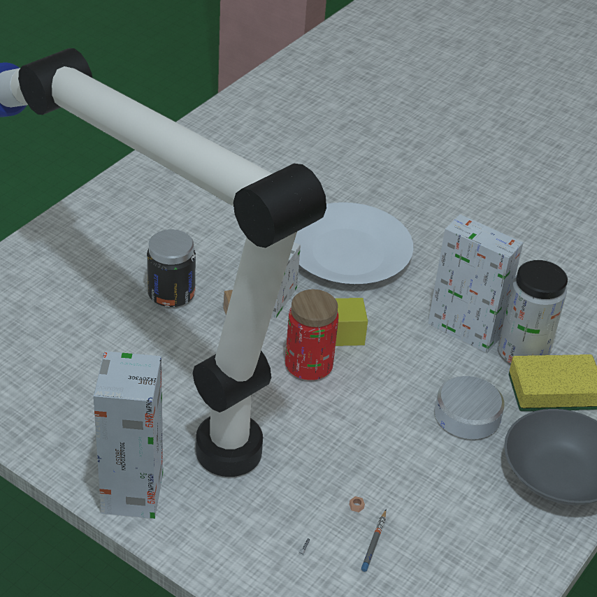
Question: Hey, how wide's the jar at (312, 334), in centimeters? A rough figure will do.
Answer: approximately 6 cm

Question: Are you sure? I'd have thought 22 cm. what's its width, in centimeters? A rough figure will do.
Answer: approximately 6 cm

